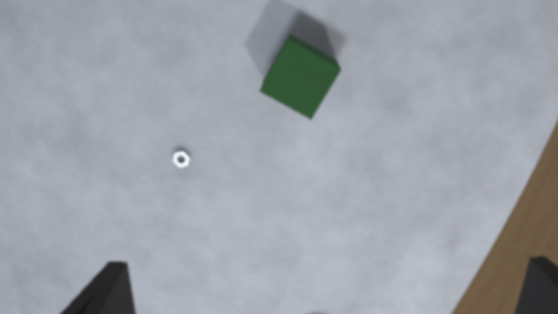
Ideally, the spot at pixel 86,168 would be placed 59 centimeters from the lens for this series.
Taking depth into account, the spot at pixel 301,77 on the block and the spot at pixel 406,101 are 10.5 centimeters apart.
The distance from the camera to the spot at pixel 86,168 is 44.1 centimeters.
